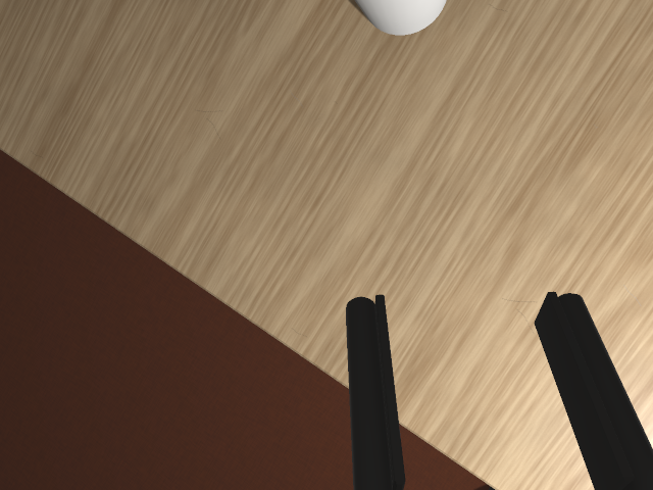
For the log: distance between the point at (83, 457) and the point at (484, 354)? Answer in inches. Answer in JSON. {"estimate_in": 46}
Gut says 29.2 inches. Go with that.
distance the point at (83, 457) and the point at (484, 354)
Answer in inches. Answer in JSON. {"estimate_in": 46}
